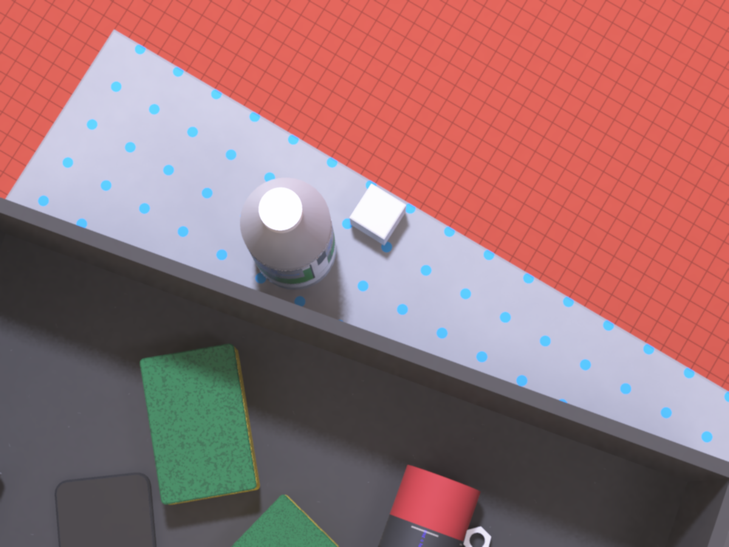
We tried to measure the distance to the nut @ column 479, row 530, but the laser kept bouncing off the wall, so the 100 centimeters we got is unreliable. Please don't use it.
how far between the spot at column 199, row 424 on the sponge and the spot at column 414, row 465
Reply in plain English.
The vector from the spot at column 199, row 424 on the sponge to the spot at column 414, row 465 has a length of 17.3 centimeters.

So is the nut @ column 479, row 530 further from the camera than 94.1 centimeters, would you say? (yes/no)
Yes

